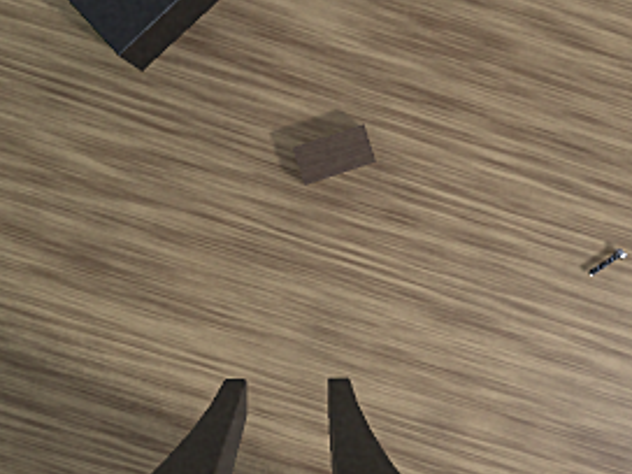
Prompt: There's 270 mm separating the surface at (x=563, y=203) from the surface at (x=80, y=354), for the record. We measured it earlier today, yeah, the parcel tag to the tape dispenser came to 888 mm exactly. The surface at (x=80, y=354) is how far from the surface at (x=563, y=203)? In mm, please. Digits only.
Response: 270

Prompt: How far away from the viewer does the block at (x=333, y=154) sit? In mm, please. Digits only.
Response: 290

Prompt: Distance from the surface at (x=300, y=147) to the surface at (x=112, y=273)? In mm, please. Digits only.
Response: 121

